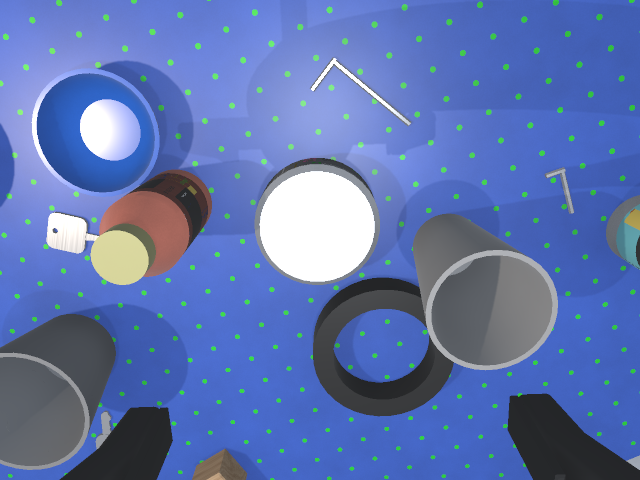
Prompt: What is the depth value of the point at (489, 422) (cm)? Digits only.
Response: 45.3

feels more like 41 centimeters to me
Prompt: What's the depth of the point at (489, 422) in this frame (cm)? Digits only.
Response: 45.3

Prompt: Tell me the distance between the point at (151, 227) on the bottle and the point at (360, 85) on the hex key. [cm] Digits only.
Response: 16.9

